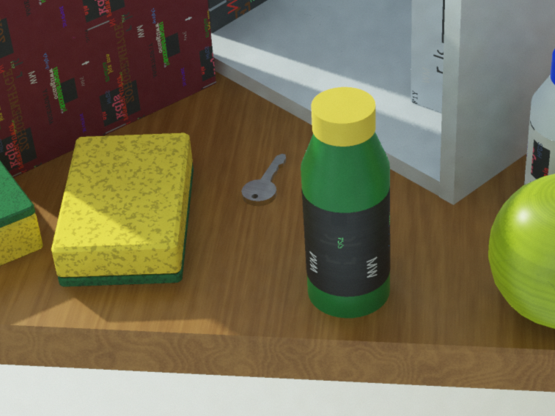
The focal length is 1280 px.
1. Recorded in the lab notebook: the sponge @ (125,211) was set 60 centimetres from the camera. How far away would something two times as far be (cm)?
120 centimetres
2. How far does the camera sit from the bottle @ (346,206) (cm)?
52.9 centimetres
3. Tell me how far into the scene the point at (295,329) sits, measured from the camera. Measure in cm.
56.6 centimetres
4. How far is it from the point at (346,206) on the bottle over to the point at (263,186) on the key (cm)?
11.9 centimetres
